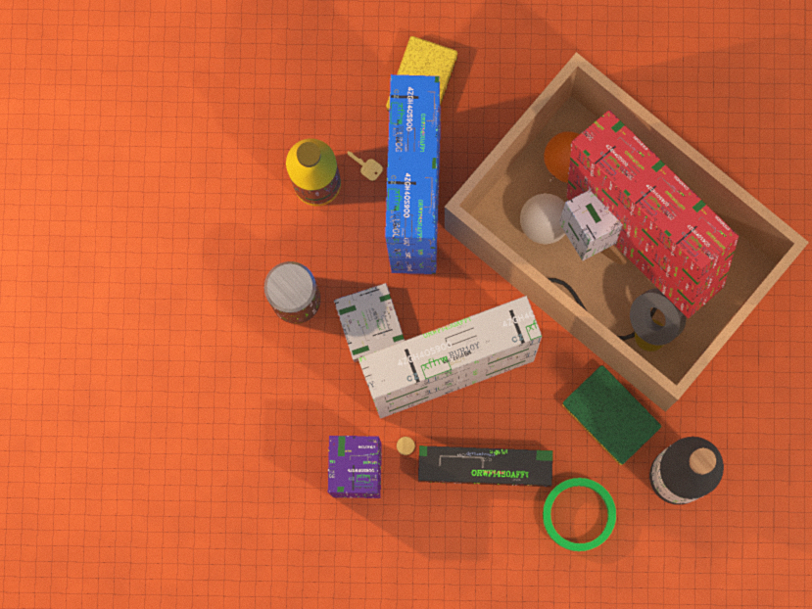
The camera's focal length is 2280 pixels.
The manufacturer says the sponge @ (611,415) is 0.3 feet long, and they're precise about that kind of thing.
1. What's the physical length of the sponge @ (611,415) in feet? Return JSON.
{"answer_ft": 0.3}
